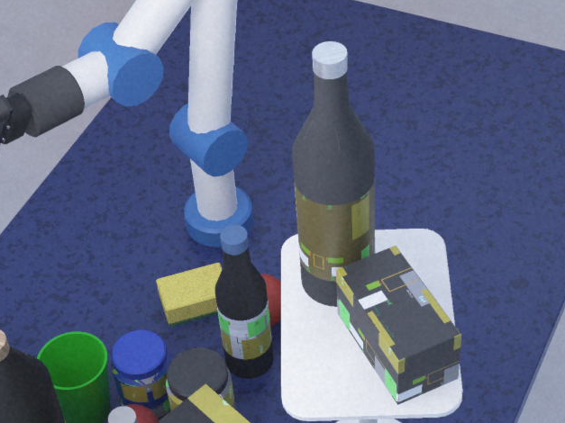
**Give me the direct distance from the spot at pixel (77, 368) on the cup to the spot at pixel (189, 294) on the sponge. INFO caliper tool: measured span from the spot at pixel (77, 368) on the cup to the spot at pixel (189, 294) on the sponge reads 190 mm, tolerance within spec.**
190 mm, going by the figure you gave.

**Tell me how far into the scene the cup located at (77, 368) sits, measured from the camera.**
The depth is 1685 mm.

